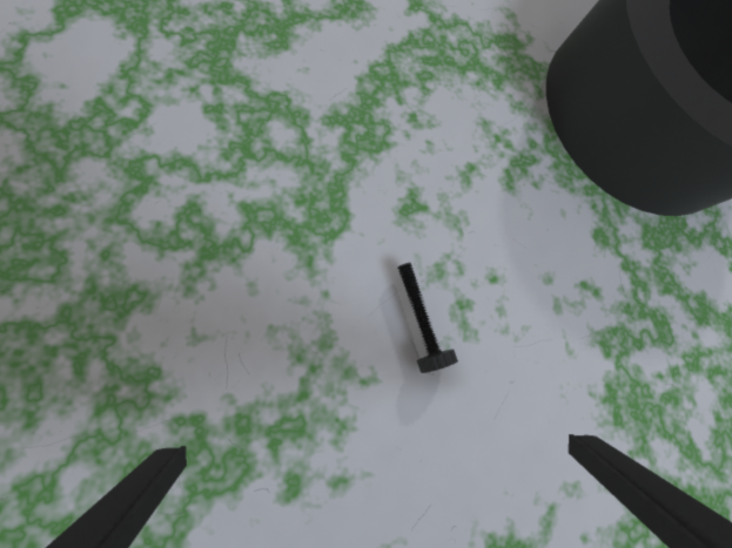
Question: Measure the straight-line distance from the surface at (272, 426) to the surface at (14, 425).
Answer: approx. 7.8cm

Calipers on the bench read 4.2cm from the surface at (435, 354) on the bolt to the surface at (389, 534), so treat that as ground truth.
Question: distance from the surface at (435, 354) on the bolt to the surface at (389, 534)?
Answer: 4.2cm

